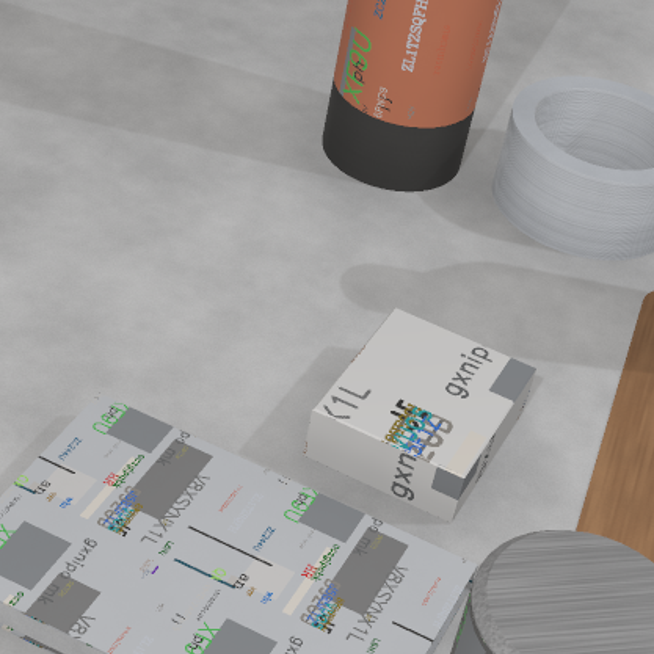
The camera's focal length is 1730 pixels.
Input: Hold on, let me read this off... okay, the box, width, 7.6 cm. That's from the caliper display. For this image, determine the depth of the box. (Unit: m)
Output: 0.744
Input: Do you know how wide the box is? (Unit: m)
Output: 0.076
